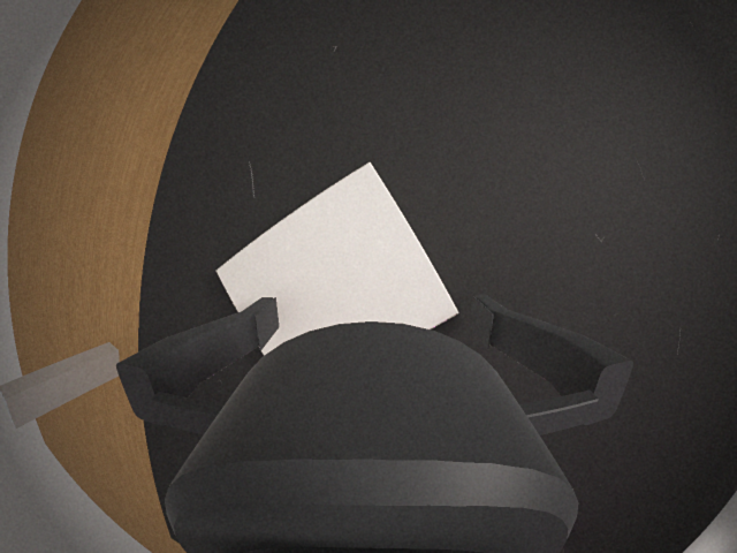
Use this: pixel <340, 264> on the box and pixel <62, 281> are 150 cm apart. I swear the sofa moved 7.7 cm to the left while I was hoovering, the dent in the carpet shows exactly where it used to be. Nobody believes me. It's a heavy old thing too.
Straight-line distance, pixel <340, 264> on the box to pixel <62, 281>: 150 cm.
